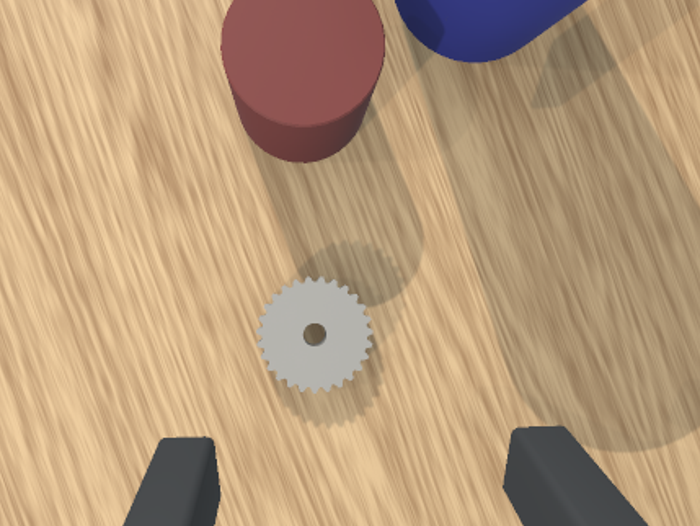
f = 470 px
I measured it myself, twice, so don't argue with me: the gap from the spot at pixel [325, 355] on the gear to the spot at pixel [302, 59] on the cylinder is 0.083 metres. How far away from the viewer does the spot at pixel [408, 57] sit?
0.162 metres
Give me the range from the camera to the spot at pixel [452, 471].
0.153 metres
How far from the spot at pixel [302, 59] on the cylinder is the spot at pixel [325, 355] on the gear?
0.083 metres
